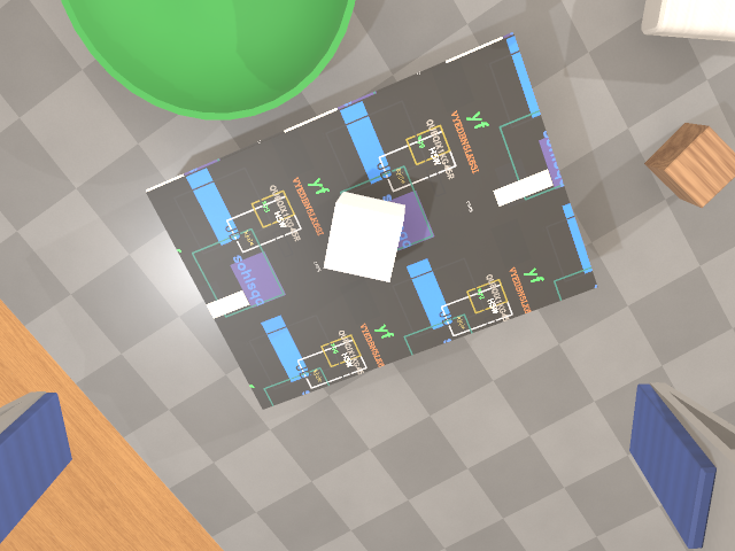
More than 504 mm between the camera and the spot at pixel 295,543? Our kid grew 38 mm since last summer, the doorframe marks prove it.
no
